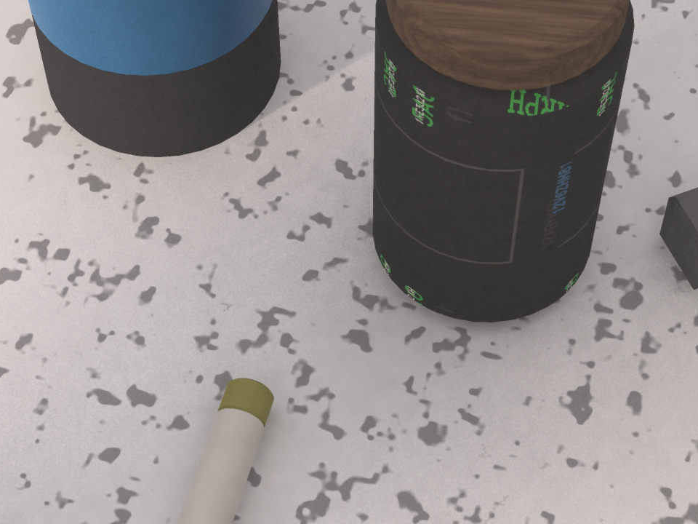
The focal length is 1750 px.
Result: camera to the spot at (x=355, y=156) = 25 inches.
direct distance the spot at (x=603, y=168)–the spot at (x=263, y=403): 5 inches
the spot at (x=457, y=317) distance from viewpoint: 23 inches
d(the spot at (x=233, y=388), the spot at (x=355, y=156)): 4 inches
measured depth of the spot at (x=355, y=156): 25 inches
